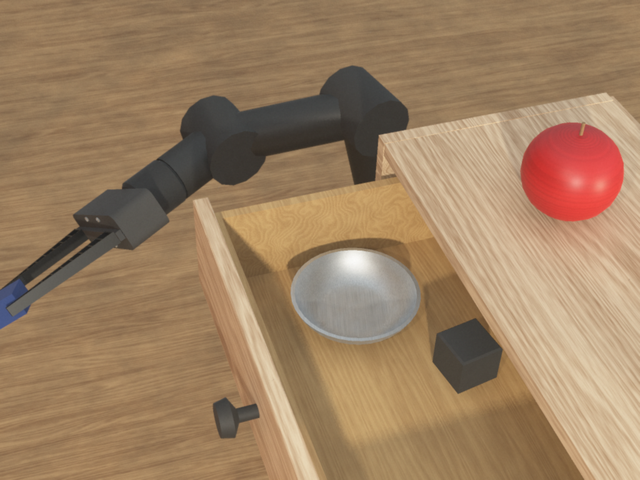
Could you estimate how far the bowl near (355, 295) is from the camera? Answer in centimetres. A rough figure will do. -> The distance between the lens and the bowl near (355, 295) is 81 cm.
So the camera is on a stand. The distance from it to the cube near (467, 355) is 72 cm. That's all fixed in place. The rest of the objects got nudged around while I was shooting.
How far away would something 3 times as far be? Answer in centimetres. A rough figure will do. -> Going by the figure you gave, it's 216 cm.
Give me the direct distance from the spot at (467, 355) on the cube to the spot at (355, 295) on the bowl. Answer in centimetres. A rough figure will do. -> Measured in 3D, the distance from the spot at (467, 355) on the cube to the spot at (355, 295) on the bowl is 12 cm.
